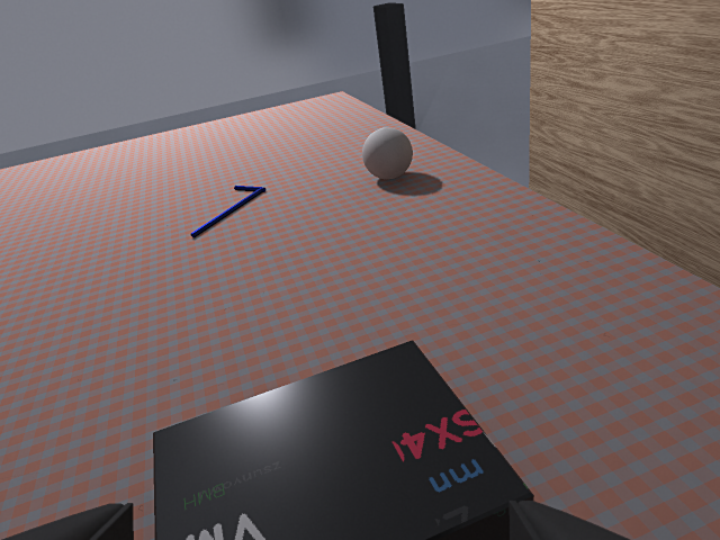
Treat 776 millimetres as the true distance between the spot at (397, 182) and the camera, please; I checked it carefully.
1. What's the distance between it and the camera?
776 millimetres.
